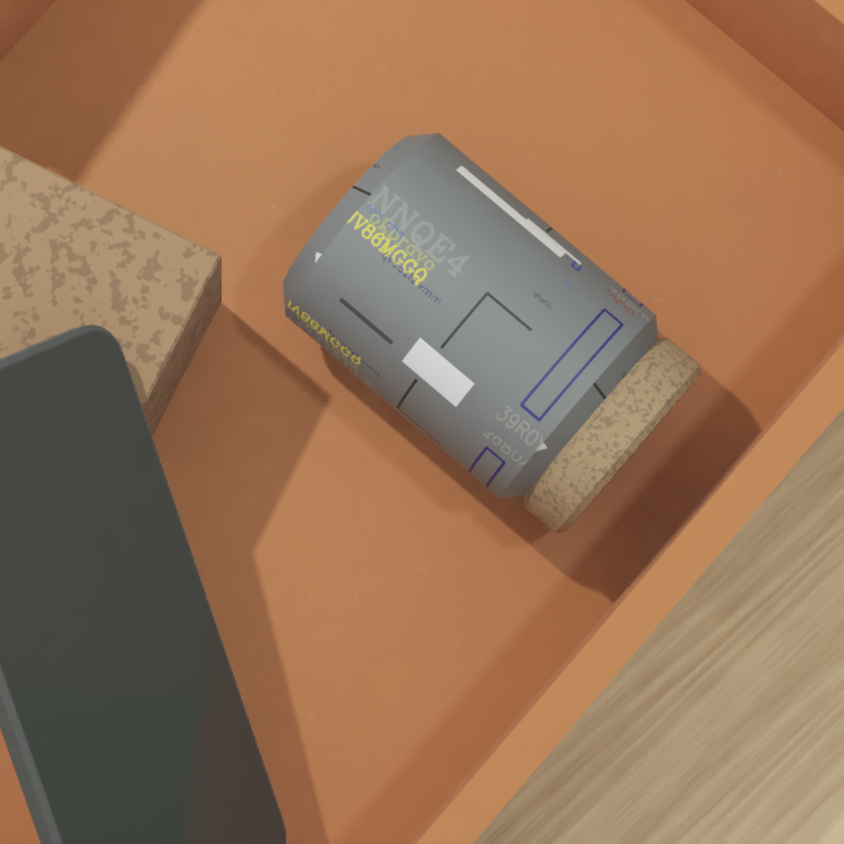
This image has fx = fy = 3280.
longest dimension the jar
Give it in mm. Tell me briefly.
It's about 104mm long.
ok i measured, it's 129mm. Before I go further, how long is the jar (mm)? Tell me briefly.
129mm, as you mentioned.
